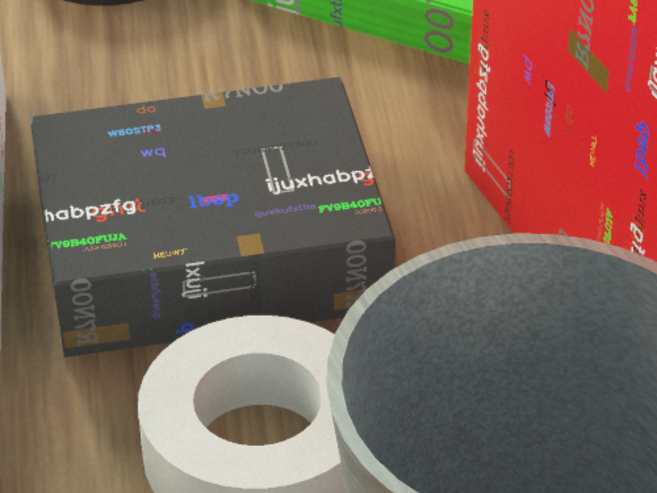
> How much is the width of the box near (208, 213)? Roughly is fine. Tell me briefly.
Around 9 cm across.
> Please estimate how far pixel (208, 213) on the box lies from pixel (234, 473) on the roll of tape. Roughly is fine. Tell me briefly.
Around 9 cm.
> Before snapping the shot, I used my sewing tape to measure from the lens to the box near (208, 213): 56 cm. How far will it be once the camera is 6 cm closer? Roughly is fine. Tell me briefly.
It works out to 50 cm.
